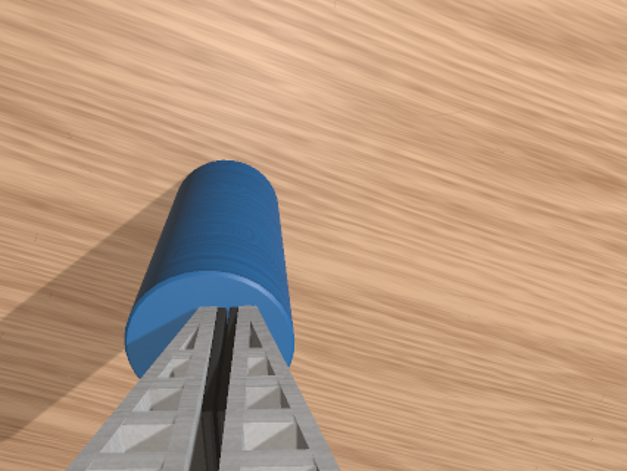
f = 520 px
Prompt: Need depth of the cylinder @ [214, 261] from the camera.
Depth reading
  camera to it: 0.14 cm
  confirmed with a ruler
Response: That 0.14 cm doesn't fit this picture. I'd estimate 11.4 cm.

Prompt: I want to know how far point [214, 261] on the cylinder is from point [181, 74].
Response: 8.6 cm

